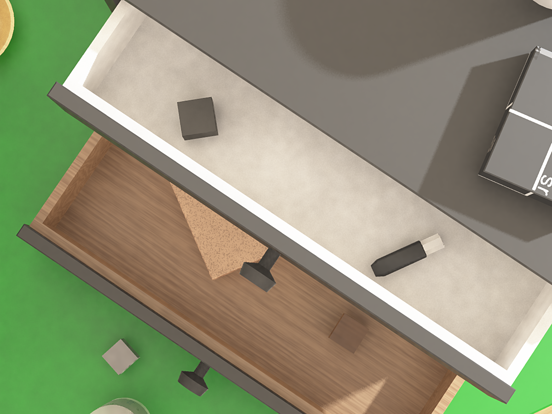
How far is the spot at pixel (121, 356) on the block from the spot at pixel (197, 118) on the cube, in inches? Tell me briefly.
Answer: Approximately 11.6 inches.
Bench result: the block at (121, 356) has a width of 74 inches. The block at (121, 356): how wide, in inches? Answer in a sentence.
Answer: That 74 inches doesn't fit this picture. I'd estimate 1 inch.
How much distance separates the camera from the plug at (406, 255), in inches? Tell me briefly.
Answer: Looks like 39.1 inches.
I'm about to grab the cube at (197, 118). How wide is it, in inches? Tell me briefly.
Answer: The cube at (197, 118): about 1 inch.
